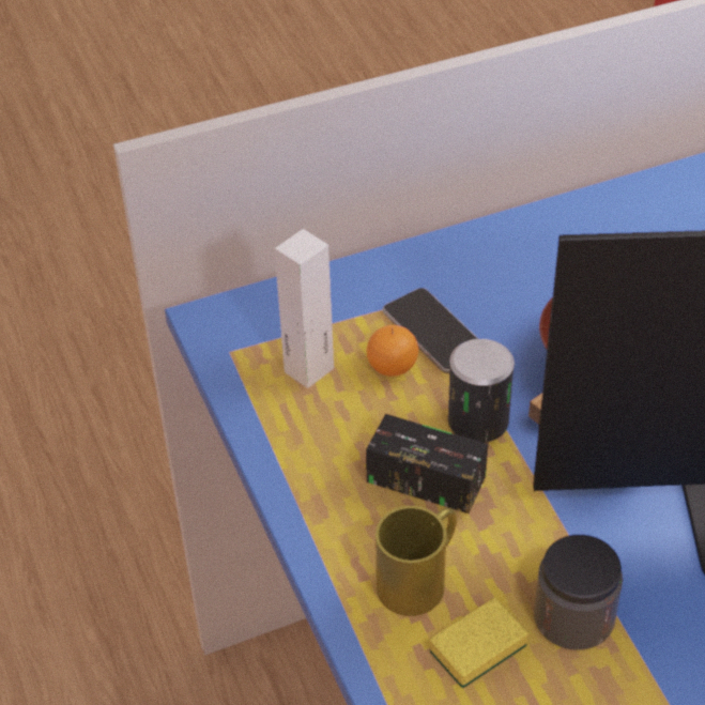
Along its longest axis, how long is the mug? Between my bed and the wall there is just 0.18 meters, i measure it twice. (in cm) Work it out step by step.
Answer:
Depth ~ 159.7 cm
Endpoints: (416, 506), (416, 615)
Size in pixels = 615 - 506 = 109 px
Focal length ~ 1490 px
Real size = depth * size in pixels / focal length = 159.7 * 109 / 1490 = 11.7 cm
